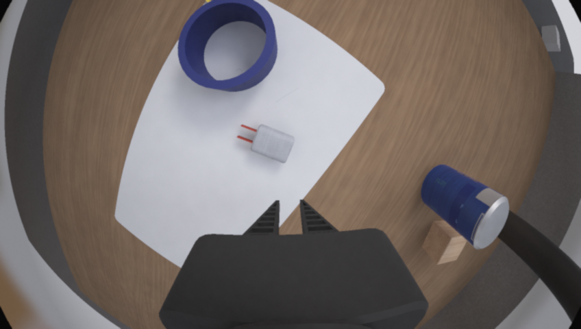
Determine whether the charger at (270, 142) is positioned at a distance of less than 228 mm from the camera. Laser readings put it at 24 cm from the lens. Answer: No
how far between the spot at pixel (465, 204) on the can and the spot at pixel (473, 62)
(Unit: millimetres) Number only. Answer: 266
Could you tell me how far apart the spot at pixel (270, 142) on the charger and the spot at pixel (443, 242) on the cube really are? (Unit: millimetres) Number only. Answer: 348
